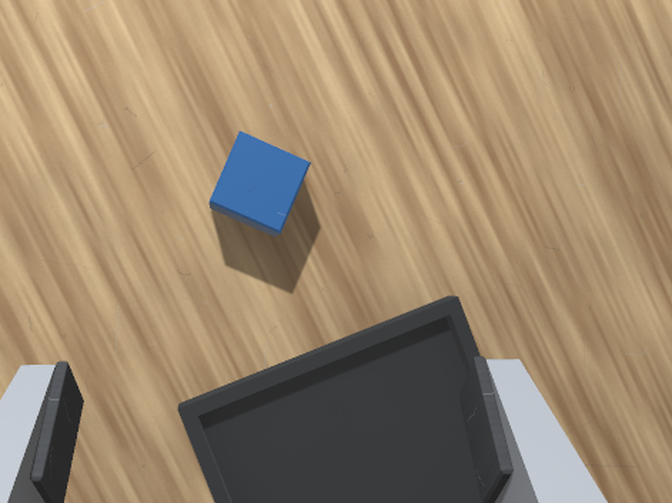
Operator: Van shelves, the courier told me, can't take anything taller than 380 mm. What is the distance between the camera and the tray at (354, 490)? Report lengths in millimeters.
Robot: 256
